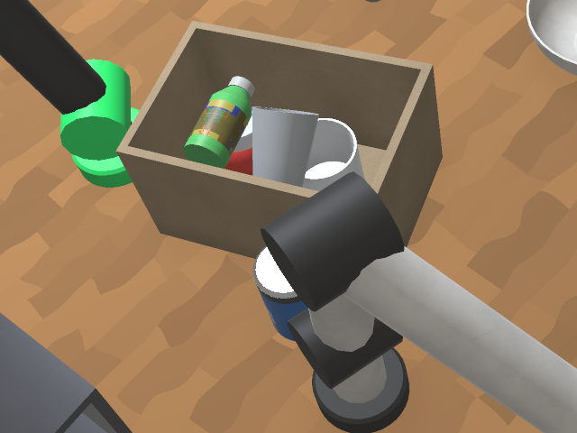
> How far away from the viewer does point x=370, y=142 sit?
1273mm.
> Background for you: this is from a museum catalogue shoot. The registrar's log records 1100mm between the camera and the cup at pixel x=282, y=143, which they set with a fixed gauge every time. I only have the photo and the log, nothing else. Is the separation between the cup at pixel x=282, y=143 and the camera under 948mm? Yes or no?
No.
